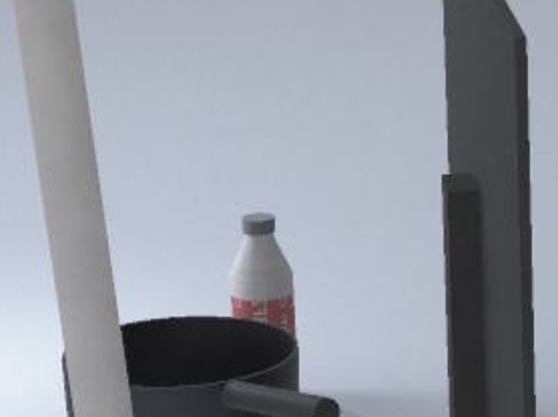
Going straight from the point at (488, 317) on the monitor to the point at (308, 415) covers 0.16 m.
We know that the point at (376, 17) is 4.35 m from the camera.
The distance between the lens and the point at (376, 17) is 4.35 m.
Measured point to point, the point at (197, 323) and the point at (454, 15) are 0.36 m apart.
